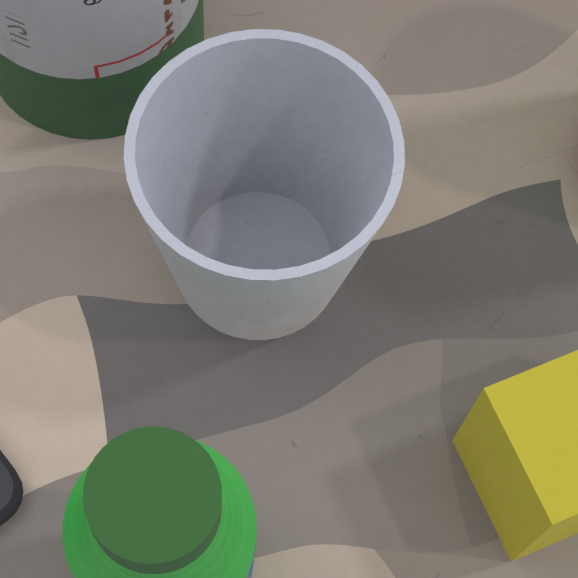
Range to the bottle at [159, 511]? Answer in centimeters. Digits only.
28.9
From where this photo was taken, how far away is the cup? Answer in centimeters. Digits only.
43.5
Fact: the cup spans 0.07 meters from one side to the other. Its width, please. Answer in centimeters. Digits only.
7
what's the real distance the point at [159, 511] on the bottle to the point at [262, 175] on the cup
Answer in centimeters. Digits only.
15.8
